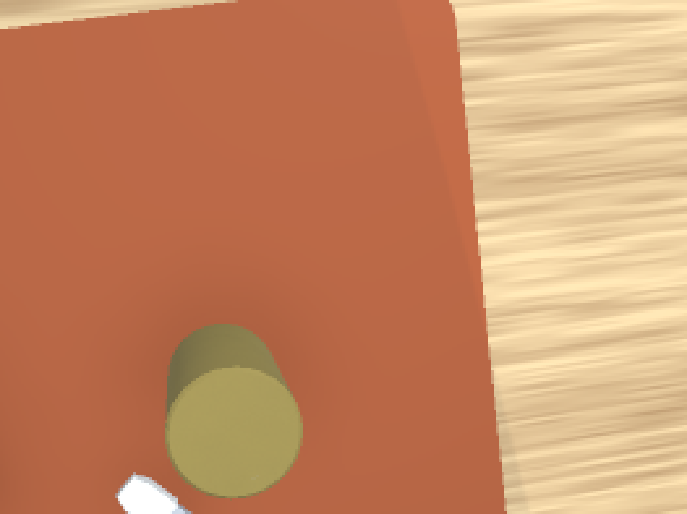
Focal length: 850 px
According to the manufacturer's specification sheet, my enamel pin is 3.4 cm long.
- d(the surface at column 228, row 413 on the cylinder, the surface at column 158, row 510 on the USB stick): 9.2 cm.
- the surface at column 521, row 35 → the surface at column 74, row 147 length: 17 cm.
